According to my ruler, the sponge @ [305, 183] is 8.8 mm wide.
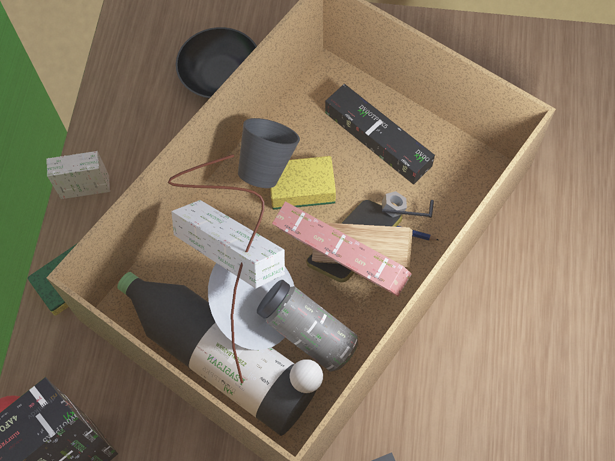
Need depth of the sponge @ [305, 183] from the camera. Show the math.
8.8 mm can't be right, so I'll go by the picture.
Actual size ~ 8.8 cm
Edges: (275, 185), (334, 179)
Size in pixels = sqrt((334 - 275)**2 + (185 - 179)**2) = 59 px
Focal length ~ 900 px
Depth = focal length * actual size / size in pixels = 900 * 8.8 / 59 = 134.2 cm
